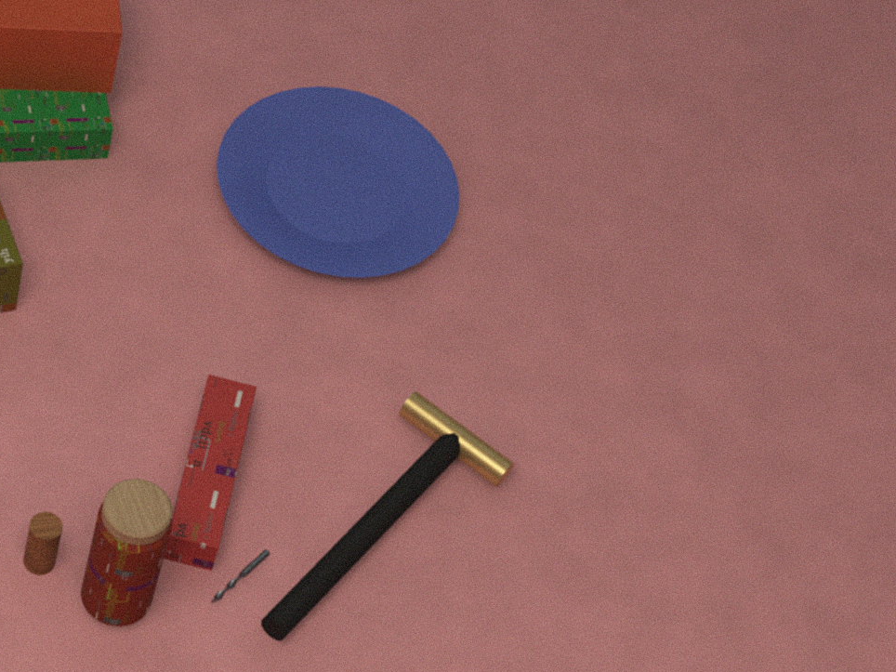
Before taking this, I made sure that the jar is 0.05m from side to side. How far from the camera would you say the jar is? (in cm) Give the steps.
Real size = 5.0 cm, as given
Opposite edges: (91, 543), (162, 561)
Size in pixels = √((162 - 91)² + (561 - 543)²) = 73 px
Focal length ≈ 2570 px
Distance = focal length · real size / size in pixels = 2570 · 5.0 / 73 = 176.0 cm
